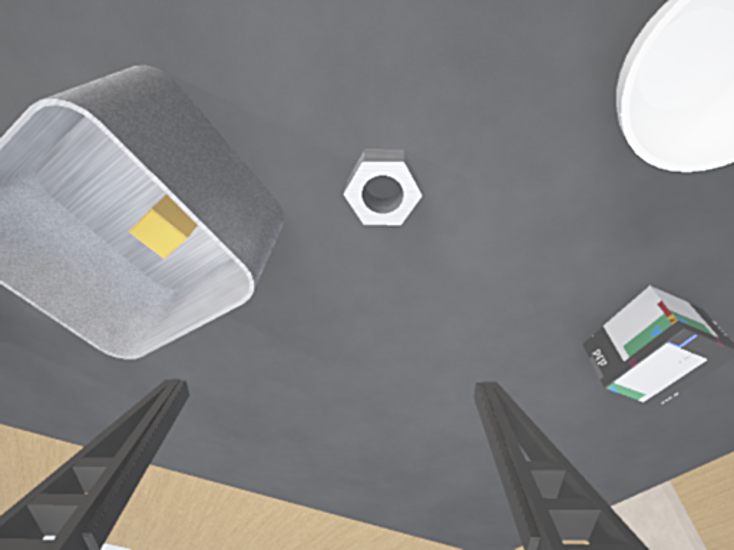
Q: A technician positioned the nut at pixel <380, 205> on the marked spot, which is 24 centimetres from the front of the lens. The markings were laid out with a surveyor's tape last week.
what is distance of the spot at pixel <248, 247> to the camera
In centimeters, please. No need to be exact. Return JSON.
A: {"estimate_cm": 21}
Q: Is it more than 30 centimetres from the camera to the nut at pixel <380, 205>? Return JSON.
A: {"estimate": false}
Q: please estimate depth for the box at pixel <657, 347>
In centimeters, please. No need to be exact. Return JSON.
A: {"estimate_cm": 25}
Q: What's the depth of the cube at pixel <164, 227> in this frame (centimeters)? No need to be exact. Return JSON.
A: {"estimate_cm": 24}
